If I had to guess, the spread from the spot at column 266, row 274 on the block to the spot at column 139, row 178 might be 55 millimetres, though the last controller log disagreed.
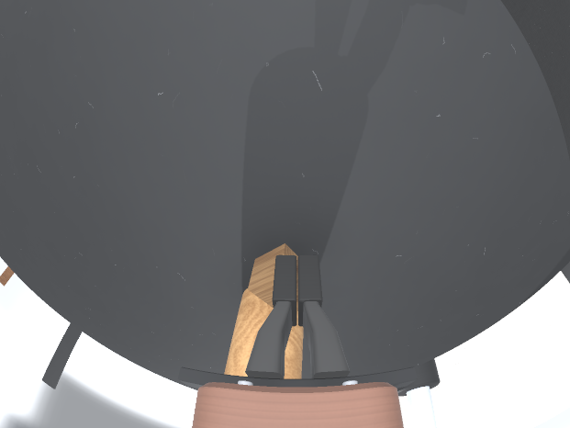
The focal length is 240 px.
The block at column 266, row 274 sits 137 millimetres from the camera.
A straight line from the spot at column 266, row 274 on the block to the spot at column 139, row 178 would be 98 millimetres long.
